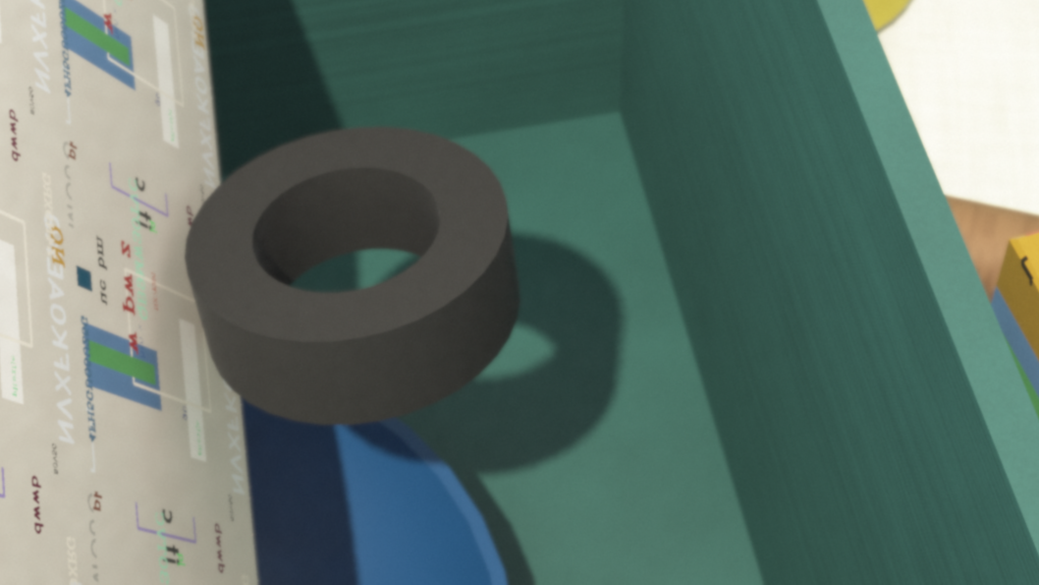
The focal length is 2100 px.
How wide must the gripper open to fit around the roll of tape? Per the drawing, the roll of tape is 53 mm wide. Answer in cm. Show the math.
Actual size = 5.3 cm (your figure)
So the width is 5.3 cm.
